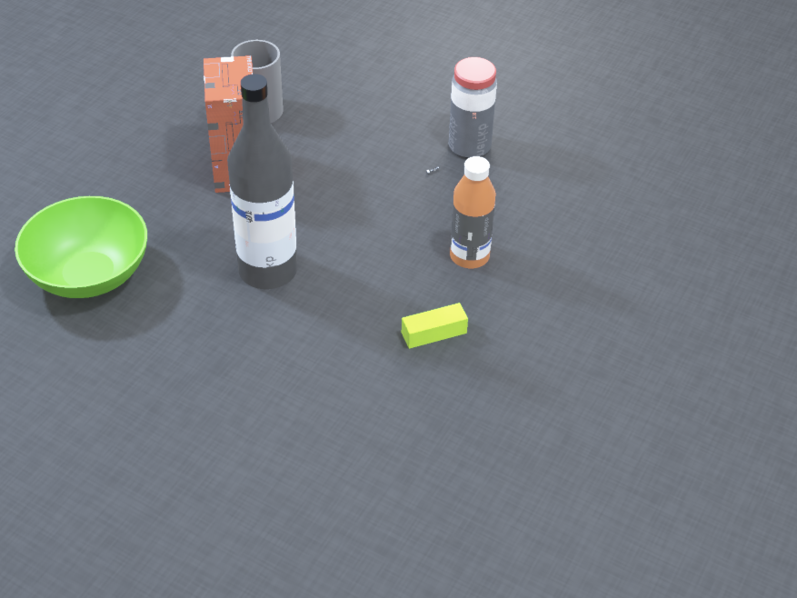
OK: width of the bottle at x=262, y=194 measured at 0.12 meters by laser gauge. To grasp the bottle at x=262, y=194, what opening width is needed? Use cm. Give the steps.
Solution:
Physical size = 12.0 cm, as given
Answer: 12.0 cm
